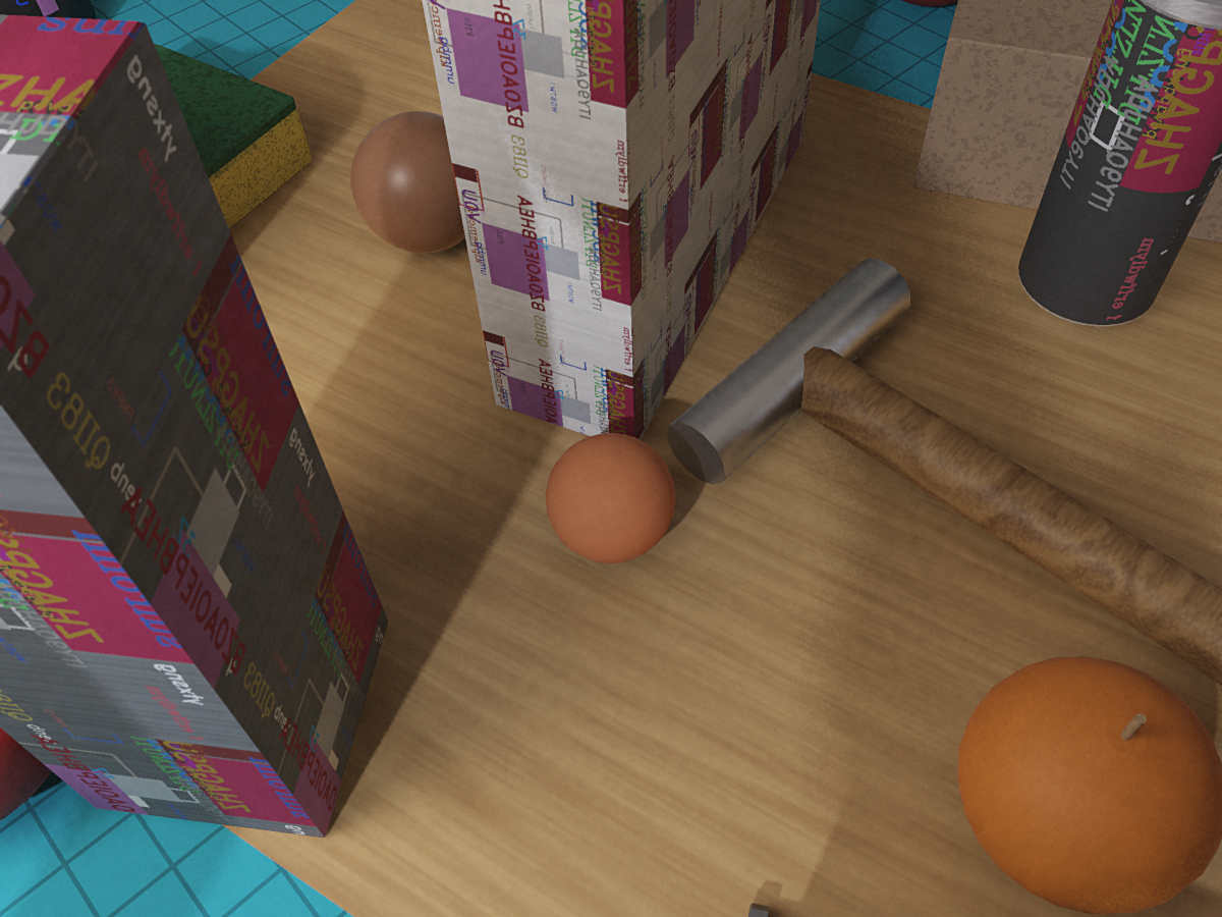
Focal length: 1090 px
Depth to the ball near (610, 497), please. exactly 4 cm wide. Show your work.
True size ≈ 4.0 cm (as stated)
Edge pixels: (546, 498), (674, 498)
Apparent size = 674 - 546 = 128 px
Distance from the camera = focal length · true size / apparent size = 1090 · 4.0 / 128 = 34.1 cm
